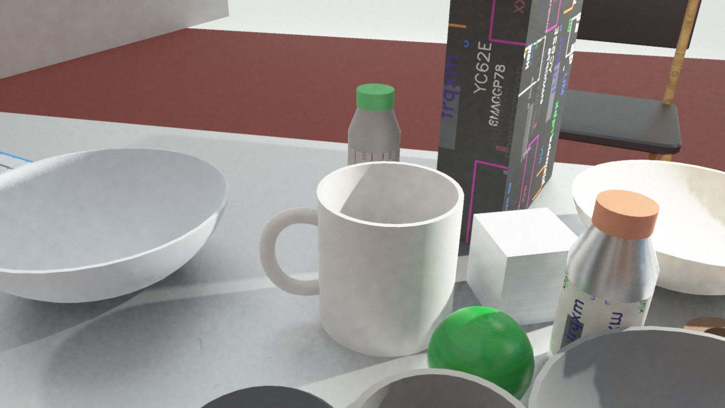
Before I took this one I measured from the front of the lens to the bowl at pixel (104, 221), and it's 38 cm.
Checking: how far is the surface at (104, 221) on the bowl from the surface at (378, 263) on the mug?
21 cm
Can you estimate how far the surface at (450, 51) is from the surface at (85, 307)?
24 cm
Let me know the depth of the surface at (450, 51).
33 cm
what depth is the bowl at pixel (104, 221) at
38 cm
